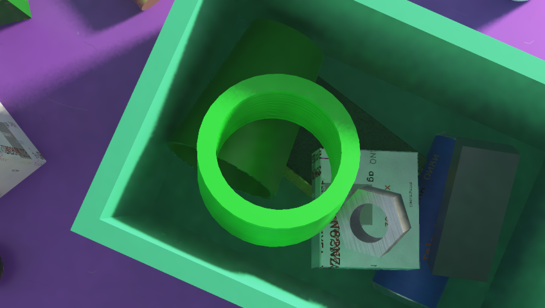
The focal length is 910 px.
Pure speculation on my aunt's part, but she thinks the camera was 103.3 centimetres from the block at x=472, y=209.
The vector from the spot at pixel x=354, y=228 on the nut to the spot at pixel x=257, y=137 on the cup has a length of 9 centimetres.
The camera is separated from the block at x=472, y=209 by 64.9 centimetres.
